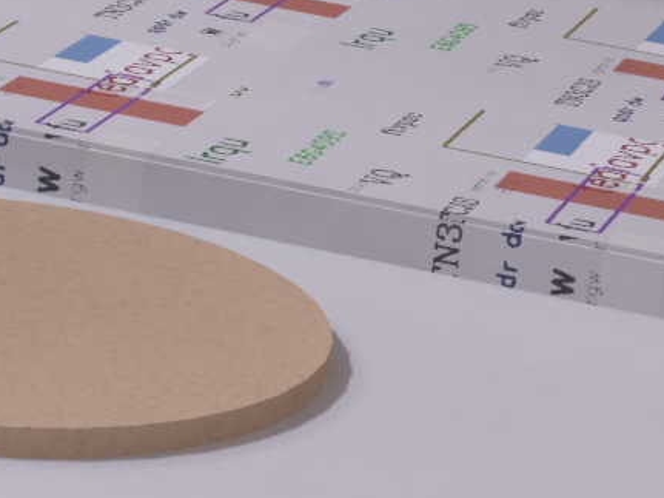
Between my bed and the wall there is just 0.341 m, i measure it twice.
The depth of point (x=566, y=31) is 0.688 m.
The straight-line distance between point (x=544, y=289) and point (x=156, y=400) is 0.089 m.
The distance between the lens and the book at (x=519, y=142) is 0.618 m.
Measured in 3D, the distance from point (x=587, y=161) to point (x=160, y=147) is 0.067 m.
